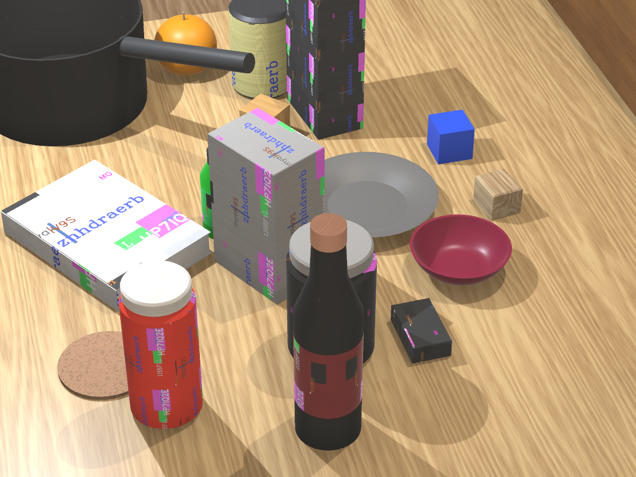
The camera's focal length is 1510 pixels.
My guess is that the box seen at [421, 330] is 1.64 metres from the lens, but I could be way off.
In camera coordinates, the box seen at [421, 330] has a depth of 1.43 metres.
